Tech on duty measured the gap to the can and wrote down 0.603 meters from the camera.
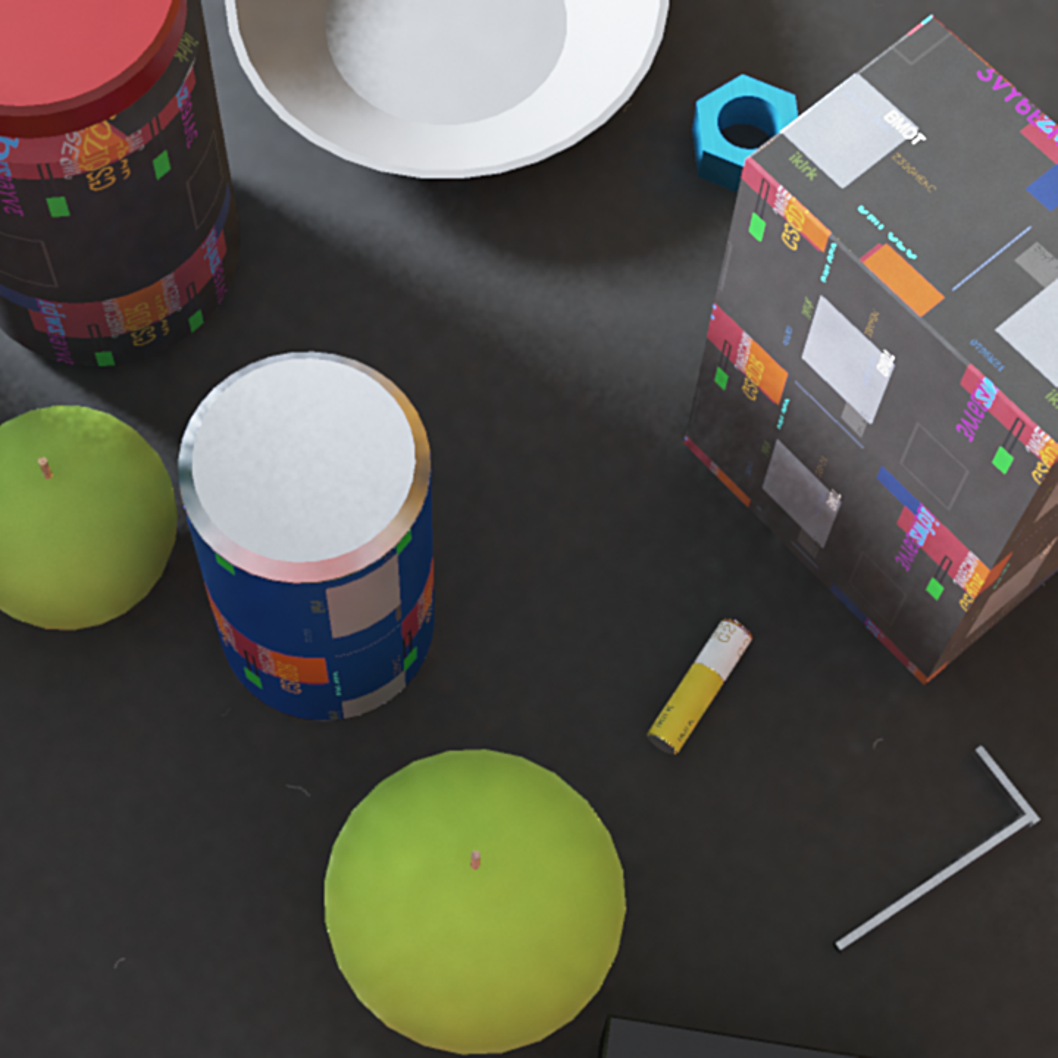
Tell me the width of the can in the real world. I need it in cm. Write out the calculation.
Depth: about 60.3 cm, as given
Edges: (193, 539), (431, 534)
Size in the image = sqrt((431 - 193)^2 + (539 - 534)^2) = 238 px
Focal length: about 2300 px
Physical size = depth * size in the image / focal length = 60.3 * 238 / 2300 = 6.2 cm
